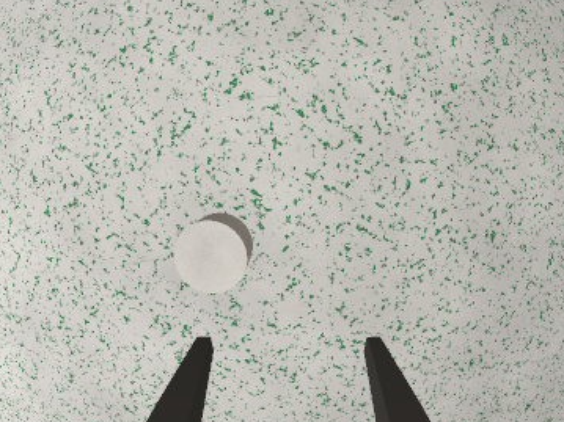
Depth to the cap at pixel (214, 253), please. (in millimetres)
140 millimeters.
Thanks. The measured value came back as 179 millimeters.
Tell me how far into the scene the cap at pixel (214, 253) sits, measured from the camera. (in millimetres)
The depth is 179 millimeters.
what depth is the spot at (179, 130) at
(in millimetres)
Depth: 203 millimeters.
